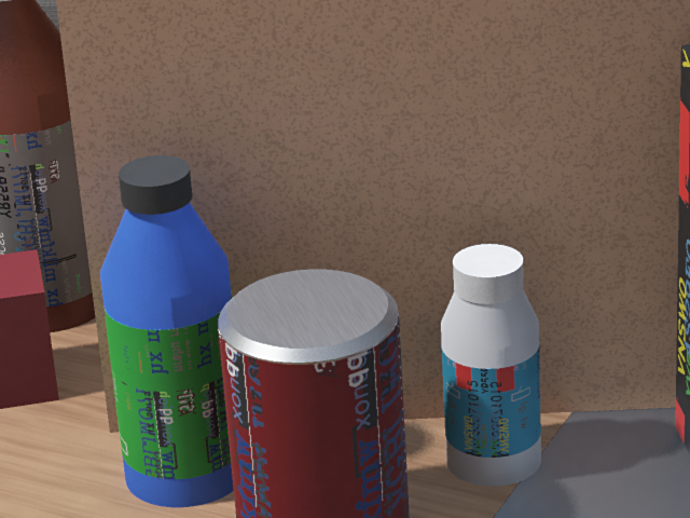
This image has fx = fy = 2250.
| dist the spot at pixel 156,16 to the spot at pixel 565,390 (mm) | 258 |
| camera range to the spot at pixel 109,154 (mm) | 981 |
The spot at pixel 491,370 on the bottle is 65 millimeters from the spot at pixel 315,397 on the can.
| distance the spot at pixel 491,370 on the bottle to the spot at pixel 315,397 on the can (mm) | 65 |
